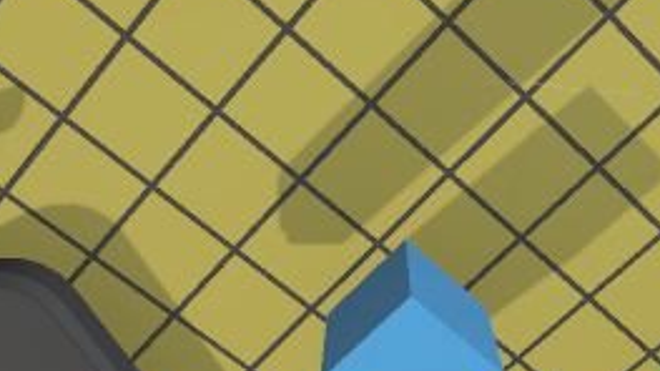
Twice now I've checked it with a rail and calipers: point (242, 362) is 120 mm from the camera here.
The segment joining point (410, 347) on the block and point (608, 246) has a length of 35 mm.
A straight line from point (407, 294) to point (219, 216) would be 31 mm long.
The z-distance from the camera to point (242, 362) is 120 mm.
